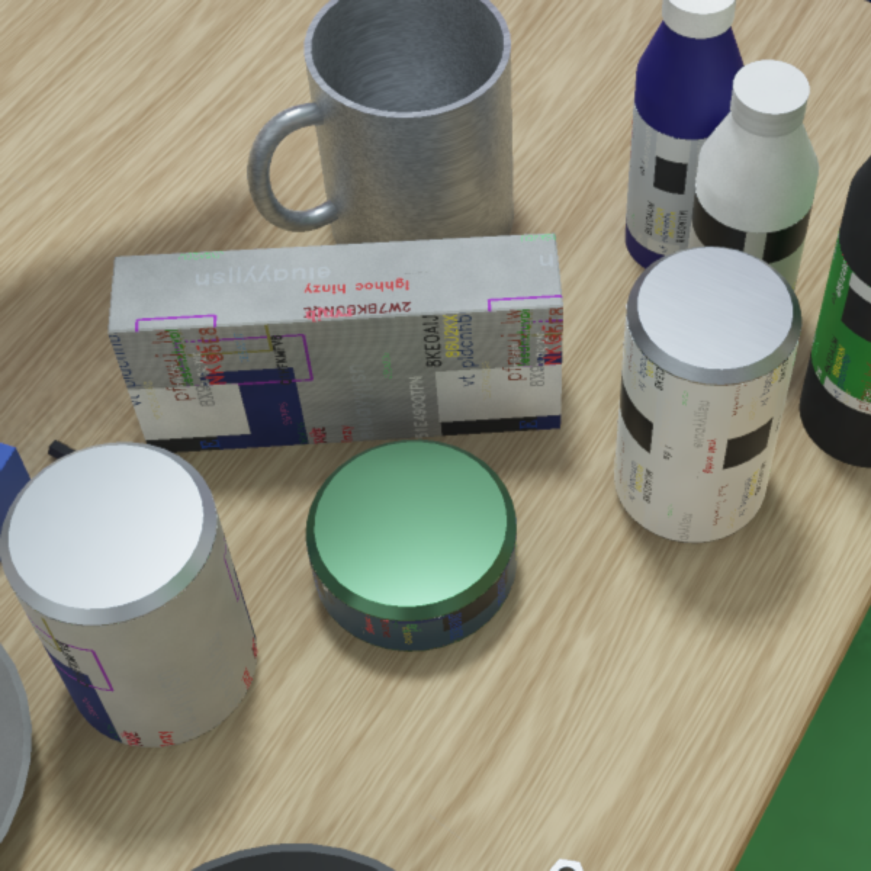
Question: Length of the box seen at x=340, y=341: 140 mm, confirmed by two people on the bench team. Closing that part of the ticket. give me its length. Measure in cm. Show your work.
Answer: Actual size: about 14.0 cm (given)
Answer: 14.0 cm
